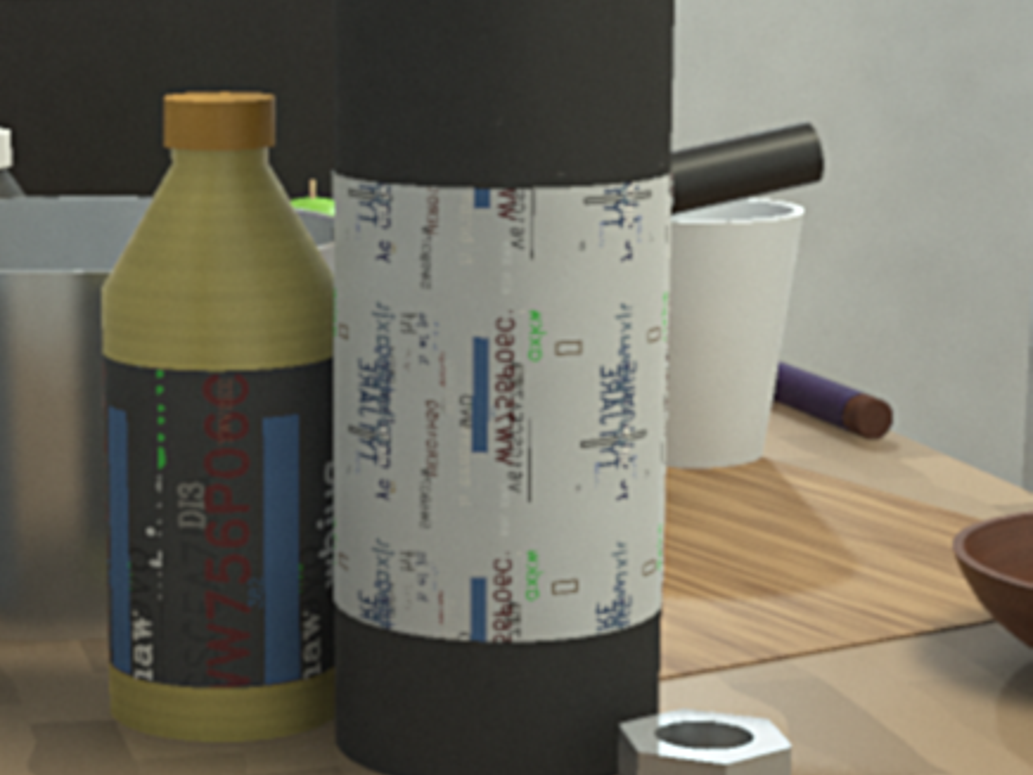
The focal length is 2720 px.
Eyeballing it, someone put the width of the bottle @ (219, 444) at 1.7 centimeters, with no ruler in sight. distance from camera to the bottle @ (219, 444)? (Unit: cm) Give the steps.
Physical size ≈ 6.2 cm
Opposite edges: (105, 417), (332, 417)
Size in the image = 332 - 105 = 227 px
Distance = focal length × physical size / size in the image = 2720 × 6.2 / 227 = 74.3 cm
